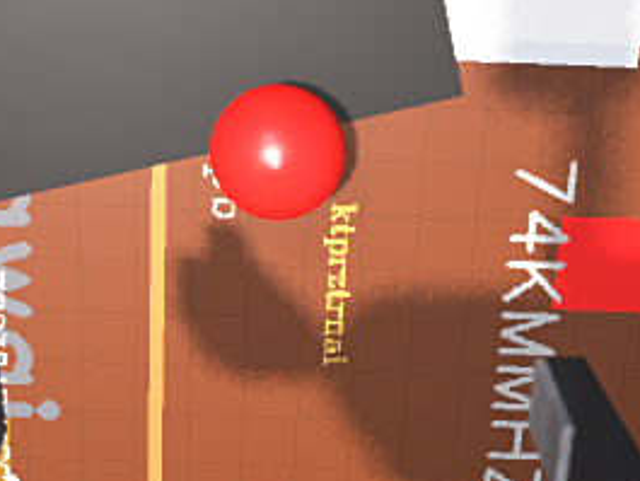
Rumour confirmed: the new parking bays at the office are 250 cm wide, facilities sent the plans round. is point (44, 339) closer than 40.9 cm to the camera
yes
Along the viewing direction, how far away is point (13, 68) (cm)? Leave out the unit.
31.9
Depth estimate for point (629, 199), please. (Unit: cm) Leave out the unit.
34.3
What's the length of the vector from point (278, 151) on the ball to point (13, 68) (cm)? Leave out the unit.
9.1
